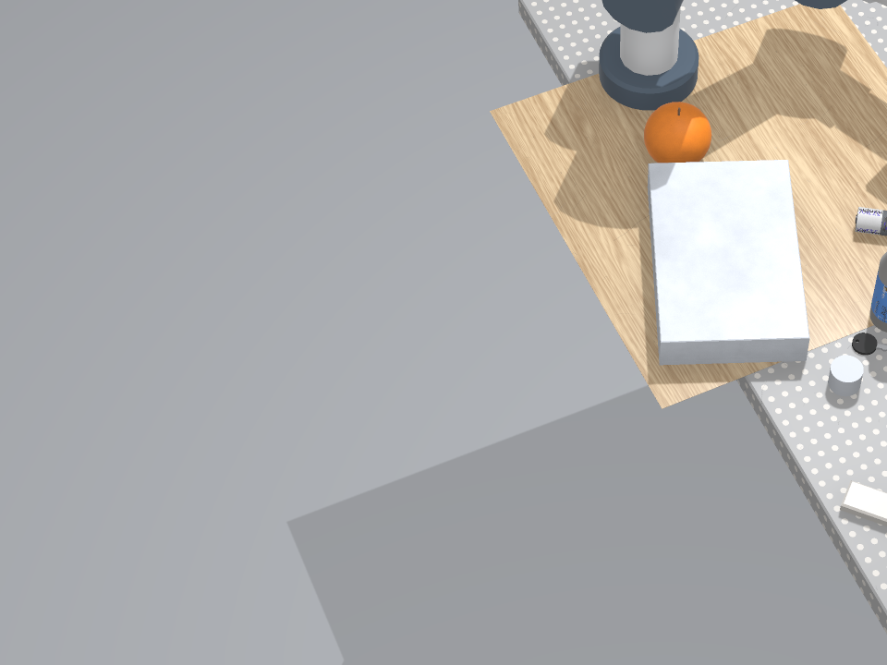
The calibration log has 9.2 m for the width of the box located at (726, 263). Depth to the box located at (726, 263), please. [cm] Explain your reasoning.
9.2 m can't be right, so I'll go by the picture.
True size ~ 14.7 cm
Opposite edges: (653, 267), (799, 257)
Size in pixels = sqrt((799 - 653)**2 + (267 - 257)**2) = 146 px
Focal length ~ 1990 px
Distance from the camera = focal length * true size / size in pixels = 1990 * 14.7 / 146 = 200.4 cm
